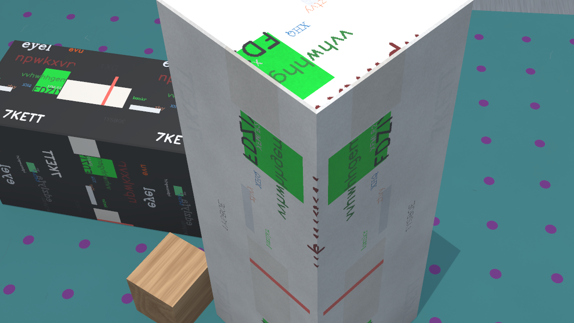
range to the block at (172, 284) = 40.2 cm
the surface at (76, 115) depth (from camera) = 42.1 cm
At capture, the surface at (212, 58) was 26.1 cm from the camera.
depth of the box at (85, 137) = 41.2 cm
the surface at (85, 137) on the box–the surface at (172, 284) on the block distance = 8.8 cm
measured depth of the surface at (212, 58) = 26.1 cm
